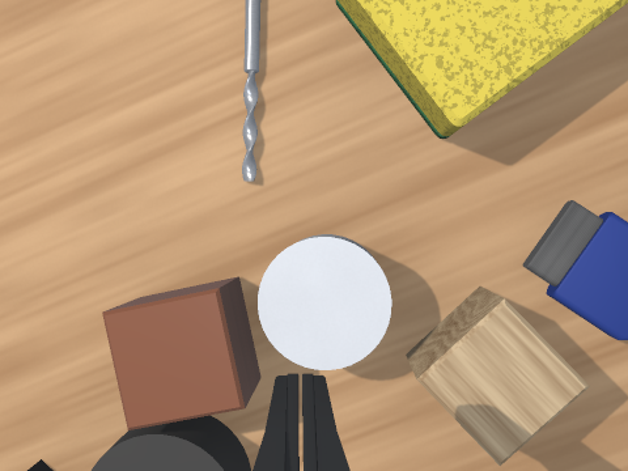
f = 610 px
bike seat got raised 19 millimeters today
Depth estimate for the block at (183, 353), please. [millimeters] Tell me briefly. Somewhere near 182 mm.
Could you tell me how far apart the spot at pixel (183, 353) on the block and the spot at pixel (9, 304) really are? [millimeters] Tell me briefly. roughly 86 mm
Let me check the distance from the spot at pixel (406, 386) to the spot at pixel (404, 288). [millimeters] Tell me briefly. Approximately 35 mm.
